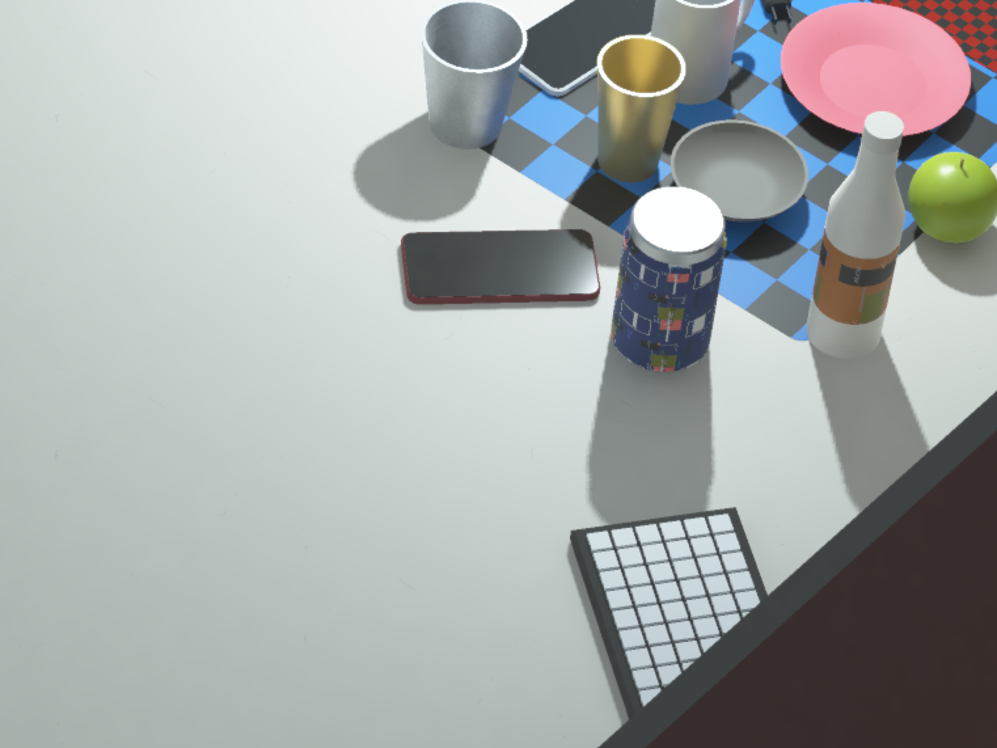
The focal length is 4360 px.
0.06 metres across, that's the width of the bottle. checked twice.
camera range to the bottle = 3.5 metres
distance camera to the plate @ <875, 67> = 3.83 metres
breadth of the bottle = 0.06 metres
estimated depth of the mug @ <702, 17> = 3.7 metres
